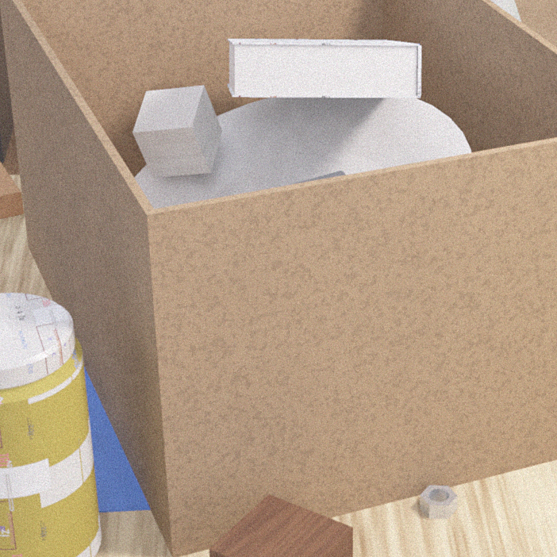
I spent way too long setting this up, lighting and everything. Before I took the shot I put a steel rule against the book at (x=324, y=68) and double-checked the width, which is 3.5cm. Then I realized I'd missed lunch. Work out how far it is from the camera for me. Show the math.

Physical size = 3.5 cm (as stated)
Edges: (324, 40), (324, 97)
Size in the image = 97 - 40 = 57 px
Focal length ≈ 1570 px
Distance from the camera = focal length × physical size / size in the image = 1570 × 3.5 / 57 = 96.4 cm
